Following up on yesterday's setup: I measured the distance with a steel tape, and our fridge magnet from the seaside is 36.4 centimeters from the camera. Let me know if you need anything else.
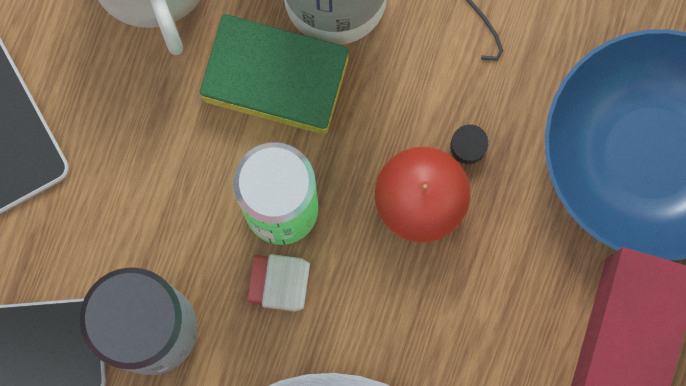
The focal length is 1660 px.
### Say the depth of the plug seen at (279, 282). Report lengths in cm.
It's 118.3 centimeters away.

